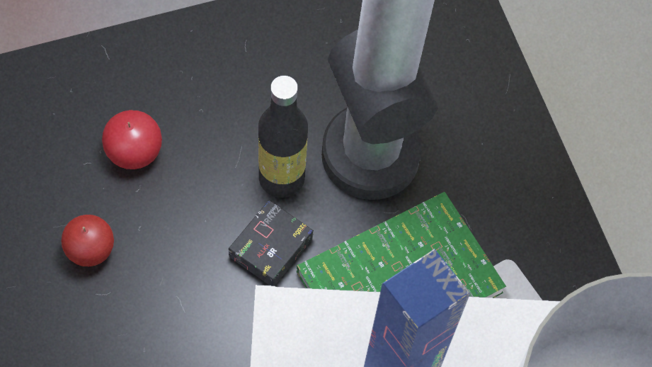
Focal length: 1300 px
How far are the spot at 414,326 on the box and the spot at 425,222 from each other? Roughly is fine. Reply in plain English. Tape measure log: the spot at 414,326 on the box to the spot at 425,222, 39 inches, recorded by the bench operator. No need to estimate: it's 39 inches.
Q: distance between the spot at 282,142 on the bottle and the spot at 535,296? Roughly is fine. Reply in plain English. Straight line: 20 inches.
